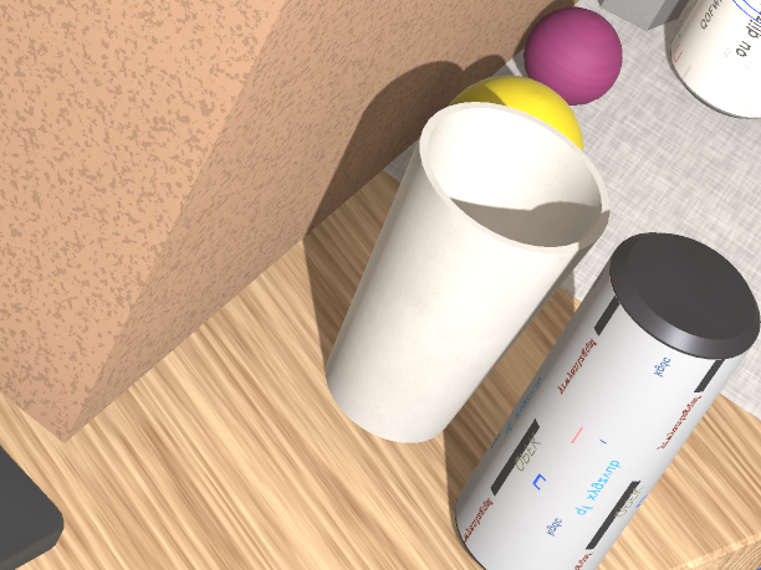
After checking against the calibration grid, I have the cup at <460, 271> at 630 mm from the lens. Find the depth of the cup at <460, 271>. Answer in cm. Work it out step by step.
Depth ≈ 63.0 cm, as given
So the depth is 63.0 cm.
